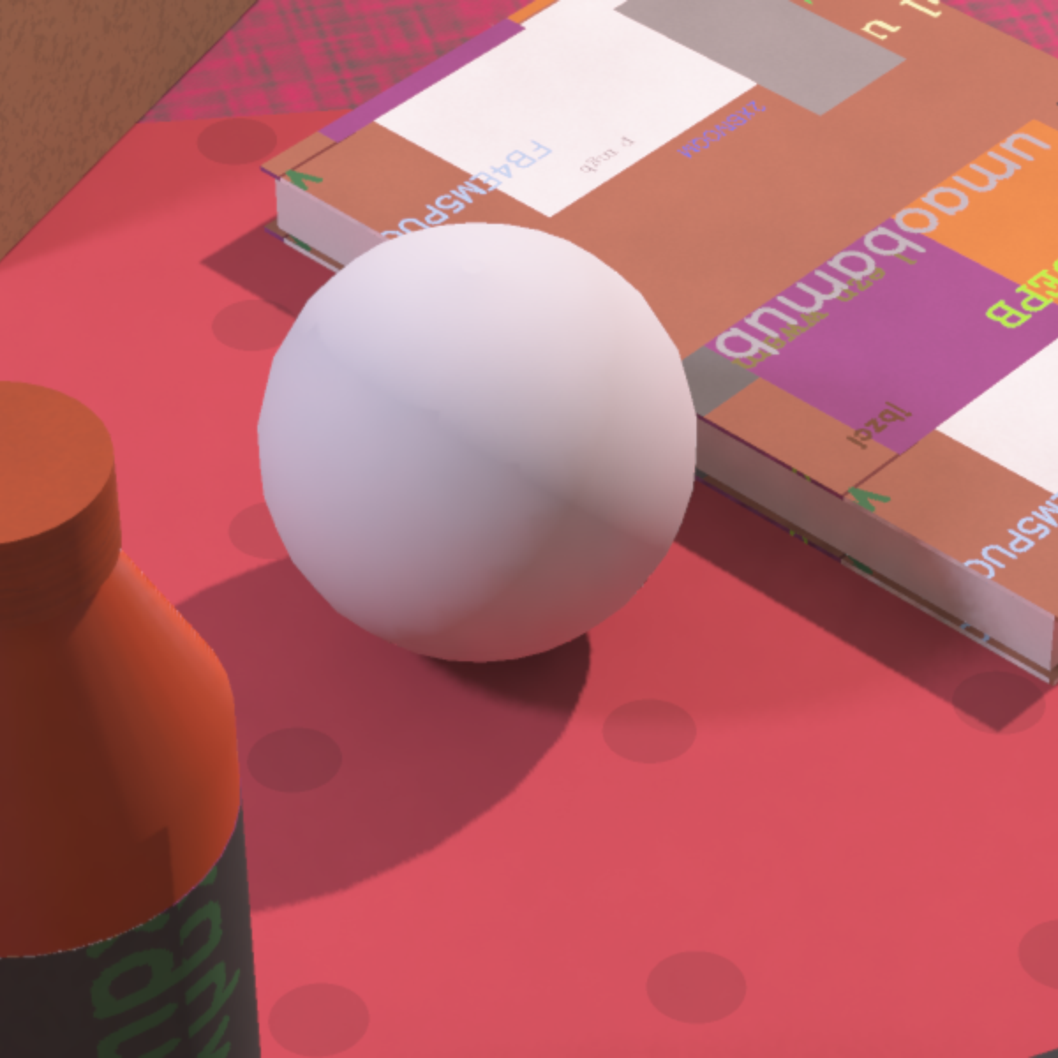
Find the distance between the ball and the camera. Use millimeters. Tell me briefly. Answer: Estimated at 639 millimeters.
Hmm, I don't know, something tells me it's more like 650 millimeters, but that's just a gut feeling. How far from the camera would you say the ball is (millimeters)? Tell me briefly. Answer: 639 millimeters, roughly.
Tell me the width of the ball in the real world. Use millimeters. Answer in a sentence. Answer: I'd say 65 millimeters.
